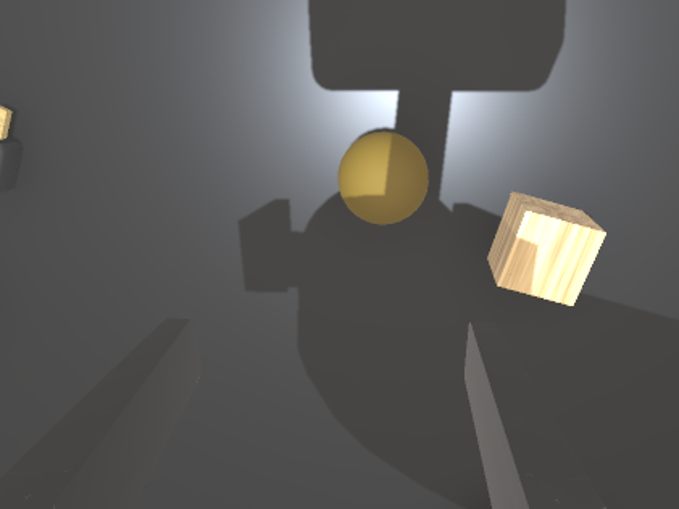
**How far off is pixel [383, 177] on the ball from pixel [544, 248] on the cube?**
Straight line: 81 millimeters.

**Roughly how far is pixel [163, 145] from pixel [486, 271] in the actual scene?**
Approximately 180 millimeters.

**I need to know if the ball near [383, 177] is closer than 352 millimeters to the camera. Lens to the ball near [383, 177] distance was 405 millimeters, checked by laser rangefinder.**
nope

